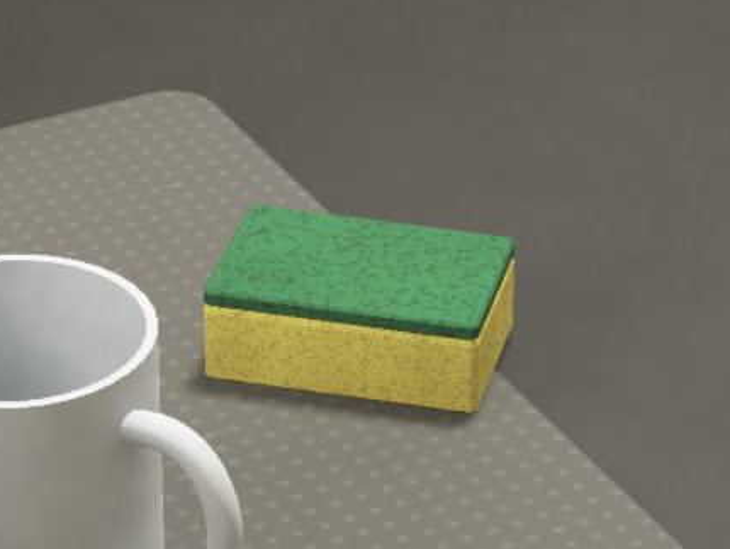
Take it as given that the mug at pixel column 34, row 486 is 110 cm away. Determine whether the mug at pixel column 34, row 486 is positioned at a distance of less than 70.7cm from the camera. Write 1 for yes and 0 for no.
0
